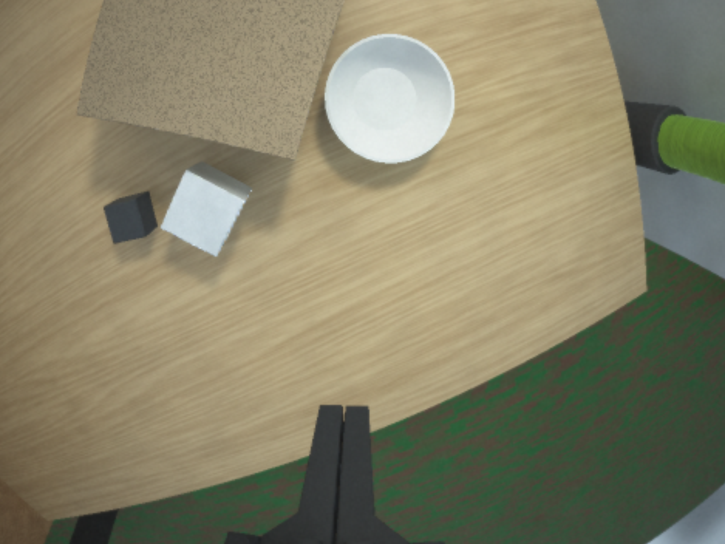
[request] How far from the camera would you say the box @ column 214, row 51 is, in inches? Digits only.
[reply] 9.4
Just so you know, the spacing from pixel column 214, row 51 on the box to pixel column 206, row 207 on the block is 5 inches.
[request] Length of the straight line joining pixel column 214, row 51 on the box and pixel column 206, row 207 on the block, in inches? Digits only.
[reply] 5
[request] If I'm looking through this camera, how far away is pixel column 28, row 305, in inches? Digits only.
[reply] 14.8
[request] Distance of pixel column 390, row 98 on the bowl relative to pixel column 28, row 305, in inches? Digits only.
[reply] 18.8
